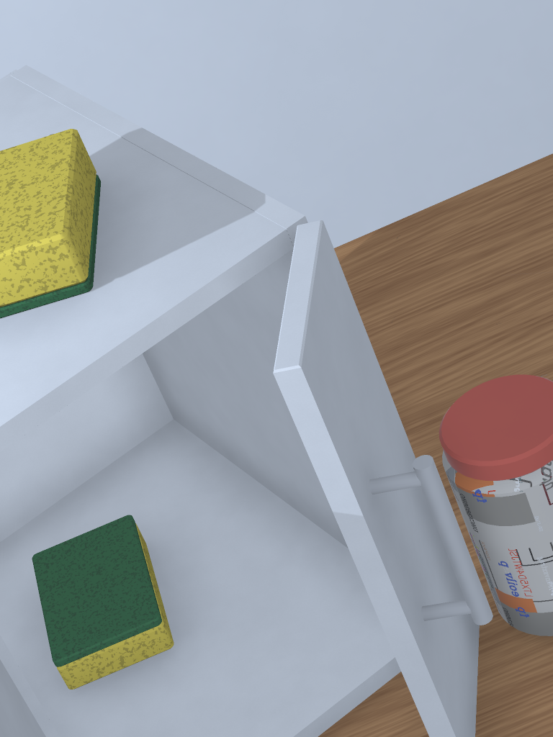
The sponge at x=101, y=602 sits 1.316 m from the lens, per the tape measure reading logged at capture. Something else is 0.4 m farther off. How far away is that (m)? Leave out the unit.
1.716
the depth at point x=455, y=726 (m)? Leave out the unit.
1.138
